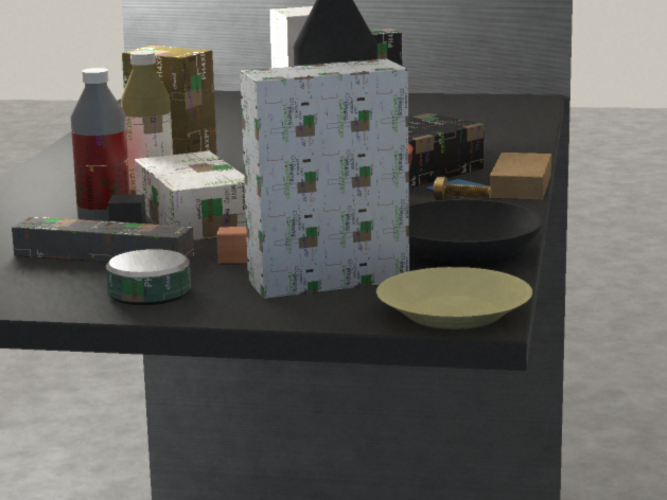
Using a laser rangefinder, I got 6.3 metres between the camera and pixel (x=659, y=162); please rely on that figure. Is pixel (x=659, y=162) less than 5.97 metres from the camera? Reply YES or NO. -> NO
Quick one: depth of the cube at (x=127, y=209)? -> 2.11 metres
